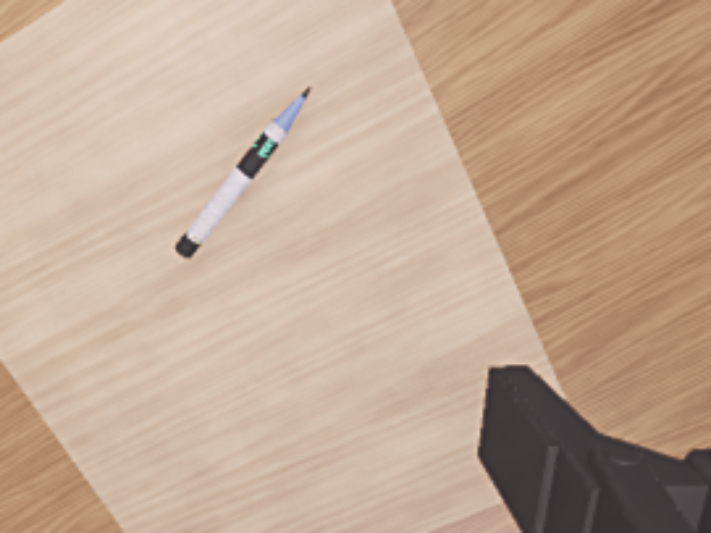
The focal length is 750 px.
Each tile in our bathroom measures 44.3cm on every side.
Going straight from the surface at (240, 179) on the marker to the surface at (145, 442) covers 18.7cm.
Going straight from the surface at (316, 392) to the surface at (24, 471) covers 20.3cm.
